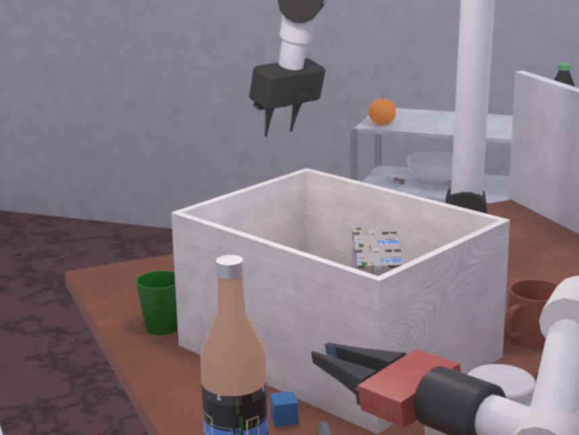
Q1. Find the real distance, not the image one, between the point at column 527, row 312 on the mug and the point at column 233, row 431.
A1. 0.59 m

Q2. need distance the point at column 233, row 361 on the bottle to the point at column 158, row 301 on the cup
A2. 0.5 m

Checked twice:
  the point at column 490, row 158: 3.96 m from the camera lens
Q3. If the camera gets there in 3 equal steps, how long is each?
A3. 1.32 m

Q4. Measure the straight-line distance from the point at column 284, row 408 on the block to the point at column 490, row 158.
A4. 2.68 m

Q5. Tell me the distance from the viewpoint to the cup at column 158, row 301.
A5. 1.69 m

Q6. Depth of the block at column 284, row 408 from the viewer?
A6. 1.44 m

